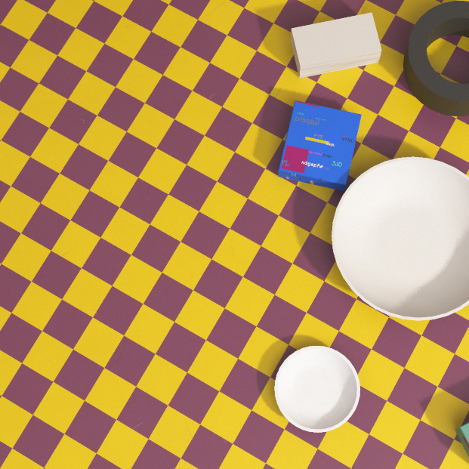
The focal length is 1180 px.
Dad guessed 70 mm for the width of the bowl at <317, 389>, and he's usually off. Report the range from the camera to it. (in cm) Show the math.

Physical span ≈ 8.5 cm
Edge pixels: (286, 358), (347, 419)
Span in the image = √((347 - 286)² + (419 - 358)²) = 86 px
Distance = focal length × physical span / span in the image = 1180 × 8.5 / 86 = 116.6 cm
